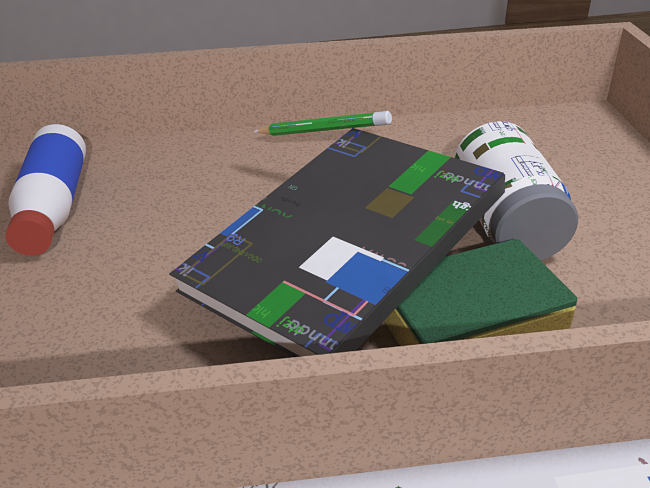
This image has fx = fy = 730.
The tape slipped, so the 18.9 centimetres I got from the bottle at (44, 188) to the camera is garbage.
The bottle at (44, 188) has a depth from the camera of 52.4 centimetres.
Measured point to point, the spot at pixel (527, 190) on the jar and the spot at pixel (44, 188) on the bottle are 33.7 centimetres apart.
